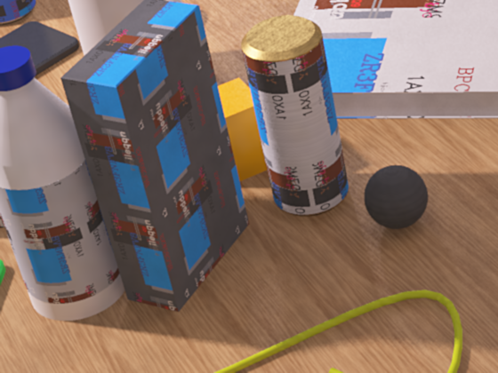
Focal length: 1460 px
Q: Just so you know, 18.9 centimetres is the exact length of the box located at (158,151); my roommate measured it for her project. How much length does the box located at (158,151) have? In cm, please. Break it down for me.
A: Actual size = 18.9 cm, as given
There's nothing to calculate: the length is 18.9 cm.
